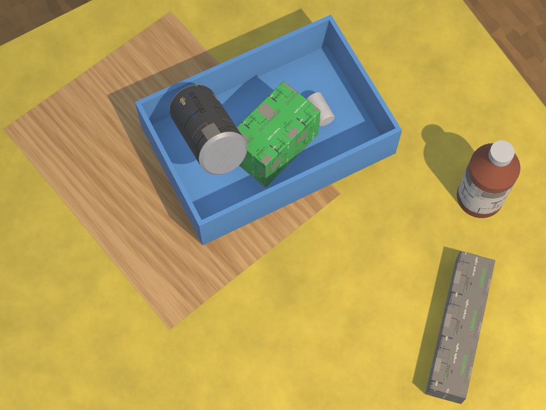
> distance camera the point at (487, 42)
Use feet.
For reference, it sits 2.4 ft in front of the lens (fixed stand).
2.4
